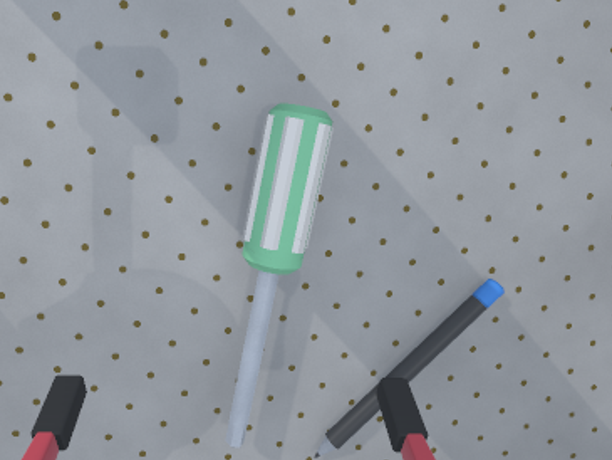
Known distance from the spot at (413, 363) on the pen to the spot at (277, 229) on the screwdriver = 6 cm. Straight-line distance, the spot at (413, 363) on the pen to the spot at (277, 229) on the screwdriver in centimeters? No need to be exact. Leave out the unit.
6
